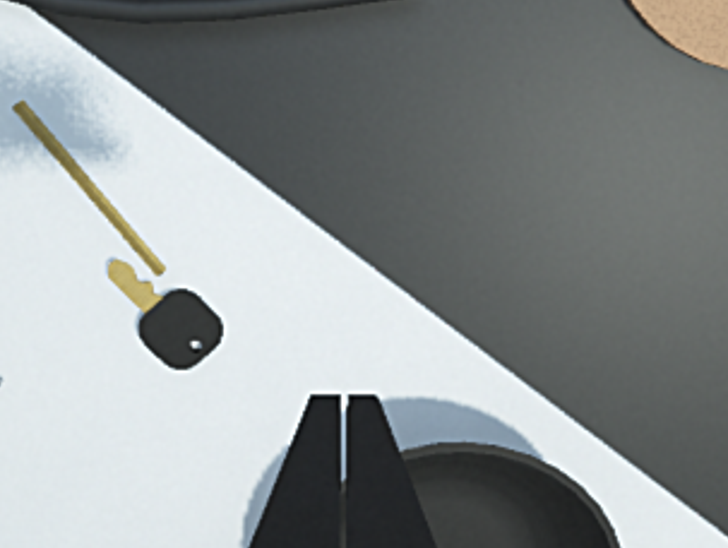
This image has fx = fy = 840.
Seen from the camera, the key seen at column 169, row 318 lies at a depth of 10.2 in.
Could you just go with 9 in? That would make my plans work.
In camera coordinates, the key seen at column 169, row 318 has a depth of 10.2 in.
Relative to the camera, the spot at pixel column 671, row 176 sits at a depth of 10.2 in.
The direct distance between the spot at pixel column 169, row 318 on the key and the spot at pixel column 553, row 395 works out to 5.1 in.
